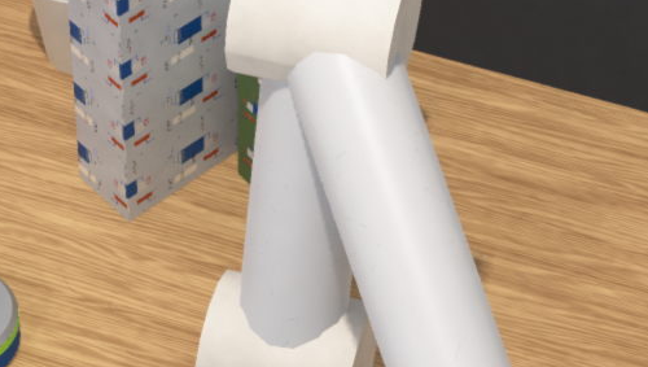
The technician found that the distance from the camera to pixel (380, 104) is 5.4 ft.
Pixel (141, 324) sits 6.4 ft from the camera.
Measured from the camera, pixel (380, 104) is 5.4 ft away.
